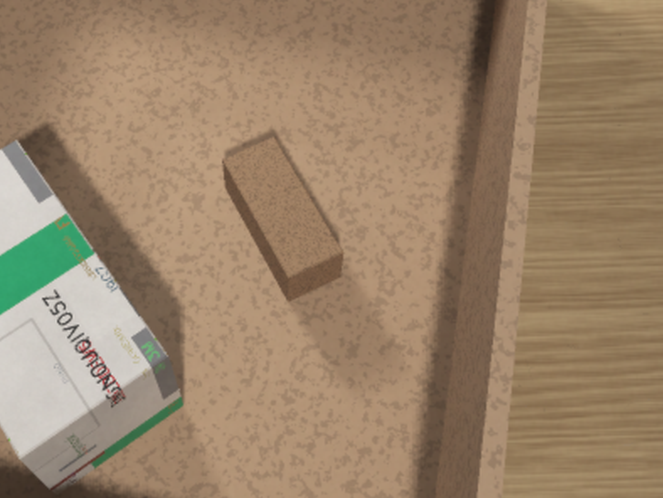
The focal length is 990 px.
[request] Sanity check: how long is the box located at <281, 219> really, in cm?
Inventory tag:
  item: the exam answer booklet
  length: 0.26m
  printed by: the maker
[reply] 7.3
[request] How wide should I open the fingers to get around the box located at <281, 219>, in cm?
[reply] 3.4
